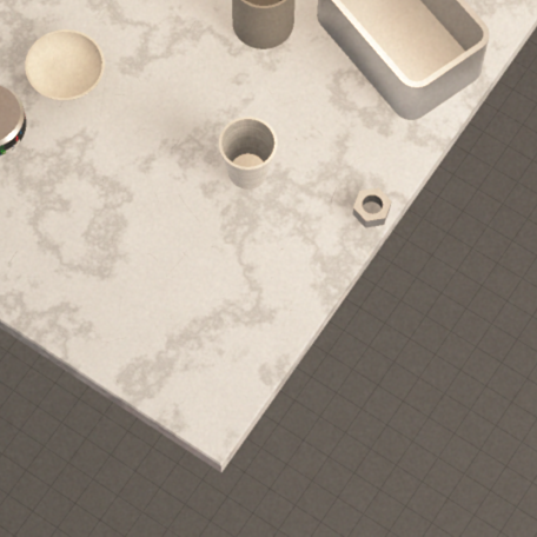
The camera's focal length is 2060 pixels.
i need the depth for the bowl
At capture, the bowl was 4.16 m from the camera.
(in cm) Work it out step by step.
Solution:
Distance from the camera: about 416.0 cm (given)
Answer: 416.0 cm
